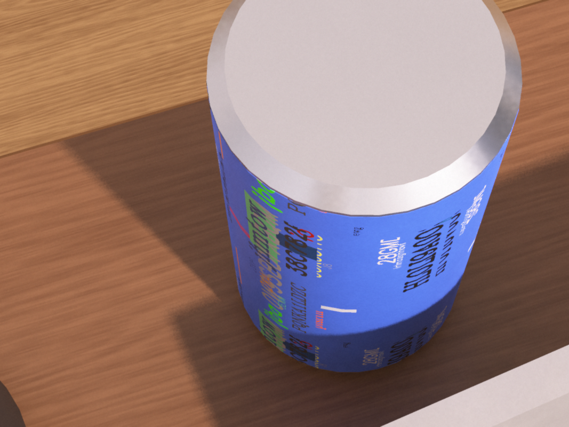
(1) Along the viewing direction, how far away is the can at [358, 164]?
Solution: 239 mm
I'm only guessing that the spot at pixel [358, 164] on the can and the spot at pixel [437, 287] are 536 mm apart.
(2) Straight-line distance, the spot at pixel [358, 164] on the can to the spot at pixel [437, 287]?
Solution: 69 mm
